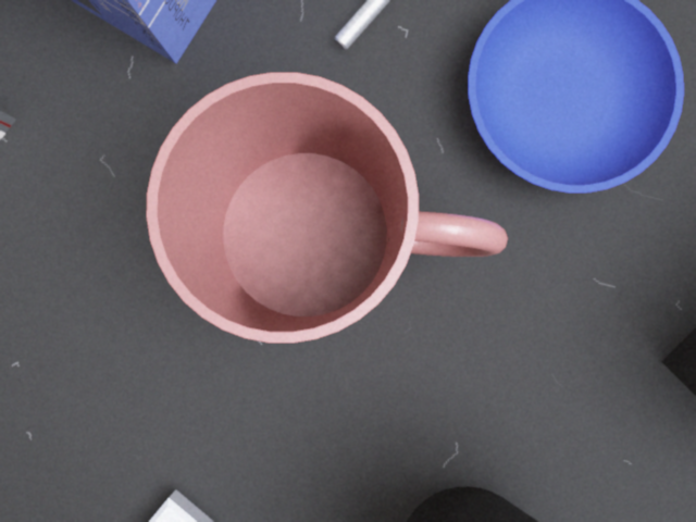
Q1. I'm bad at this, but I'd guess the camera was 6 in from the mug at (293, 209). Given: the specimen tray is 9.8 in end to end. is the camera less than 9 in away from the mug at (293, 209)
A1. no

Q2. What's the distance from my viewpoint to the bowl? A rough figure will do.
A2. roughly 11 in

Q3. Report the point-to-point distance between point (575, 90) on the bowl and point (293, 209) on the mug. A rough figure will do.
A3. roughly 5 in

